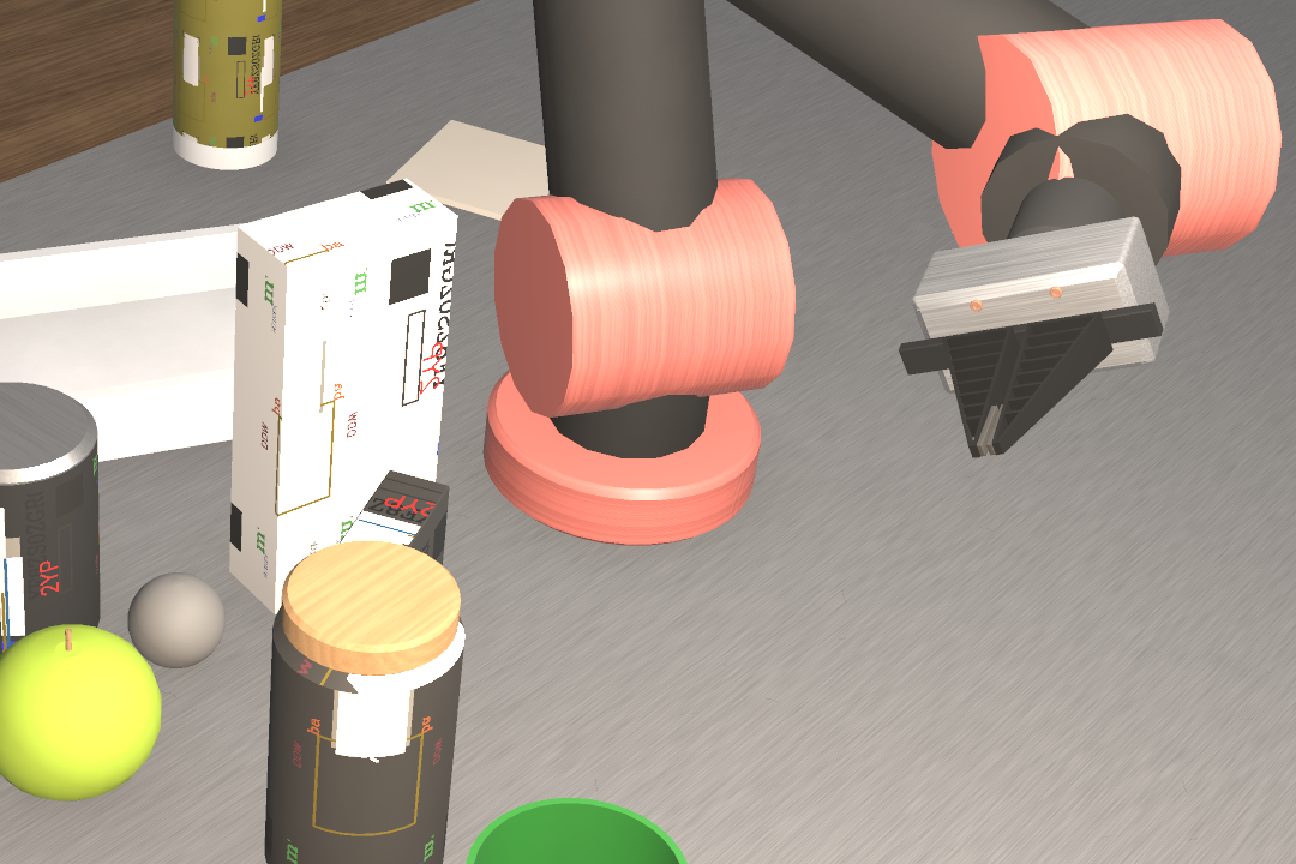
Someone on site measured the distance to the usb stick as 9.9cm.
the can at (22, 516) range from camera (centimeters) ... 100.1
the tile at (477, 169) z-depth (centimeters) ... 147.8
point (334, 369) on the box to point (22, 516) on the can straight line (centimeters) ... 14.7
